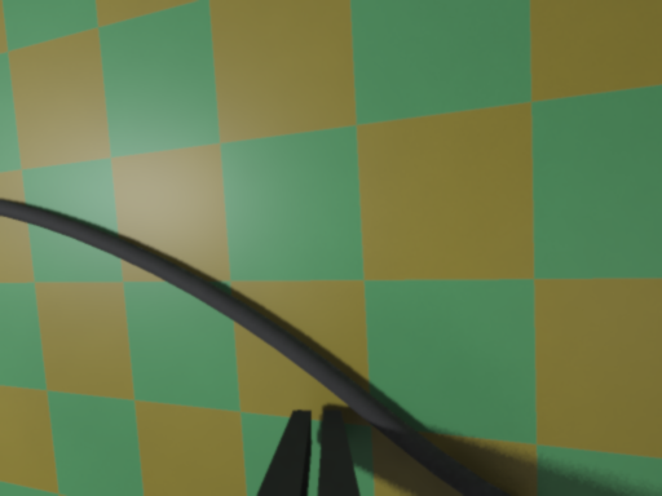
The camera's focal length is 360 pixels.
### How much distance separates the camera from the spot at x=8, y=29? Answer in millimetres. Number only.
110

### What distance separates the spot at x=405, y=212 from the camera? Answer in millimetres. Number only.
81

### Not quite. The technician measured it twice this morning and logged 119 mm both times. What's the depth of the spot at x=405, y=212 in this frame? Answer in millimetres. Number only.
119

